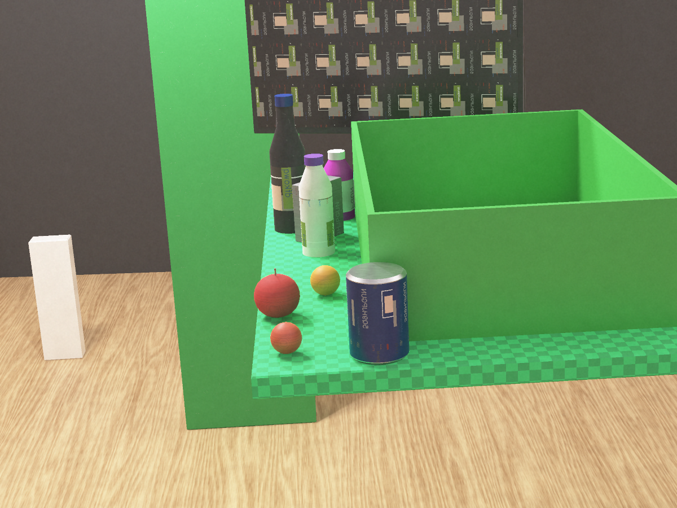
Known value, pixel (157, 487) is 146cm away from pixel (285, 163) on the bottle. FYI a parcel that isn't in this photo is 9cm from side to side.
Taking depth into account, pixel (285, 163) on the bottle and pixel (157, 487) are 146cm apart.
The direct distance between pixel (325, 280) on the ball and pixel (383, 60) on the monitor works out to 69cm.
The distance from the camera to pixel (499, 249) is 163cm.
